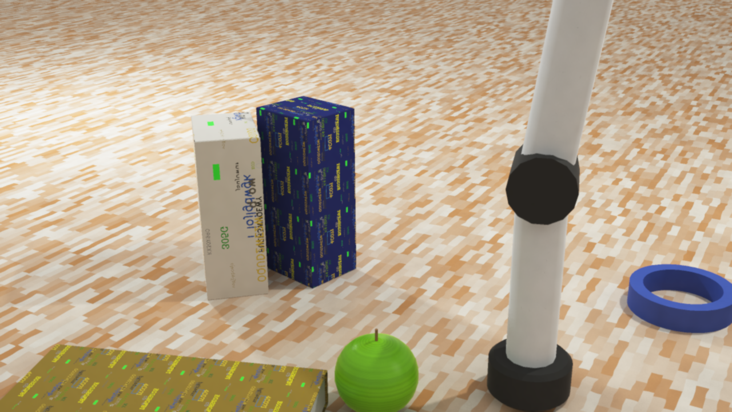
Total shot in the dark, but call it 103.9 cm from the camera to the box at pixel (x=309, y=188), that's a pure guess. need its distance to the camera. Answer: 85.1 cm
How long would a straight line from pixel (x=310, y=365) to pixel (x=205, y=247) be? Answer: 17.8 cm
